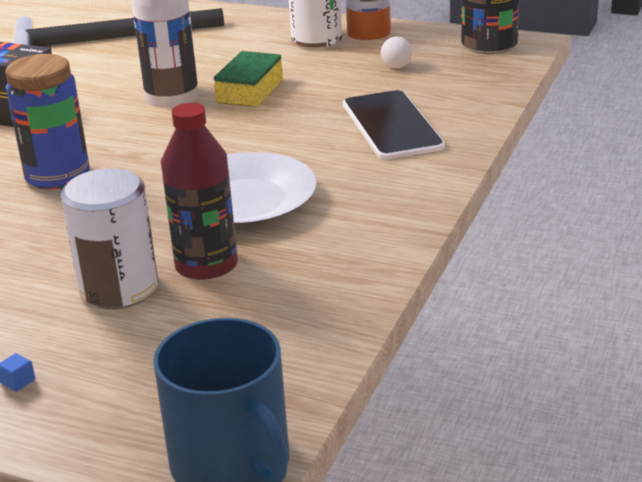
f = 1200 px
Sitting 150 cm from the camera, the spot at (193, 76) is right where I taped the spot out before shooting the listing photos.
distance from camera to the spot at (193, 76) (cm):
150
